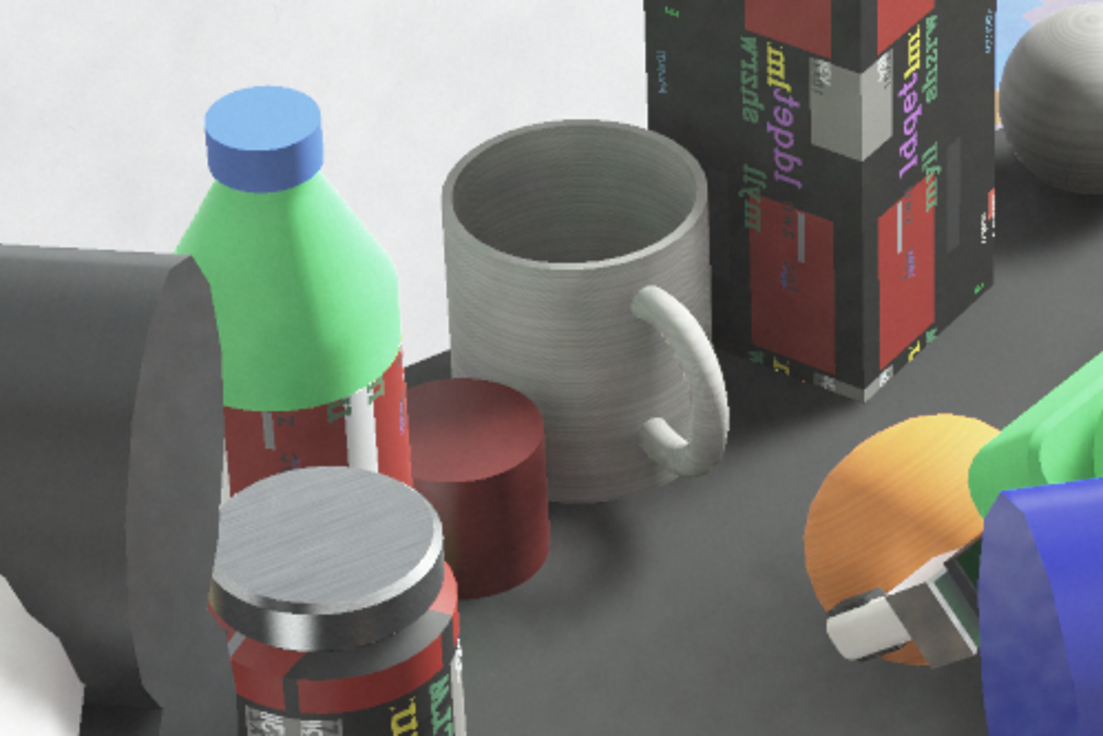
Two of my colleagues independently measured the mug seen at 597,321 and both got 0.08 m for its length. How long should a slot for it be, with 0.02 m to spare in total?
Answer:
That comes to 0.1 m.
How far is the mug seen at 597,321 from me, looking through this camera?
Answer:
1.19 m.
